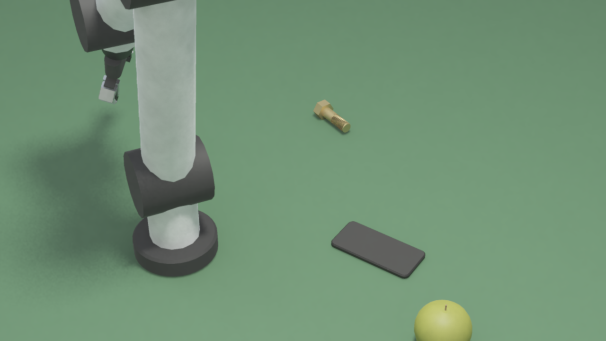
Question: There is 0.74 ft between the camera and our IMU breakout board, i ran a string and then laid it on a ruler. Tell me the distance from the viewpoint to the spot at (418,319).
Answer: 4.6 ft

